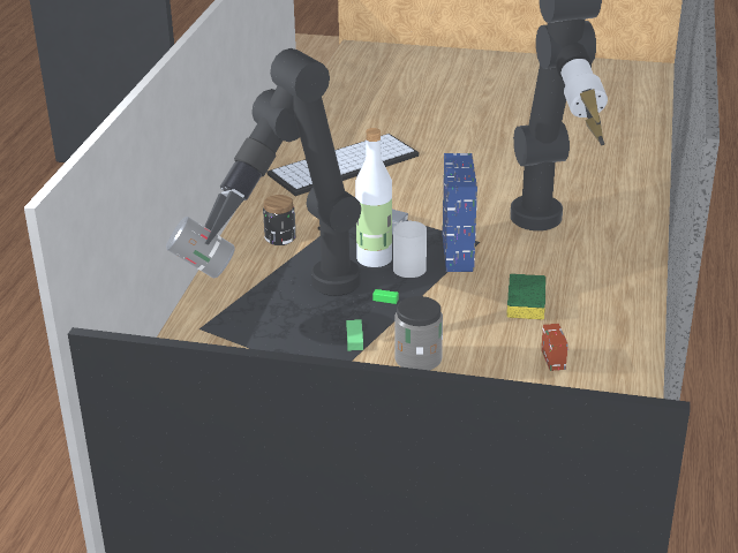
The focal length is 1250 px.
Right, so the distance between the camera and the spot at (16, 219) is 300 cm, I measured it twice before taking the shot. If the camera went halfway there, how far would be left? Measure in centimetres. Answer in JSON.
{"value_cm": 150}
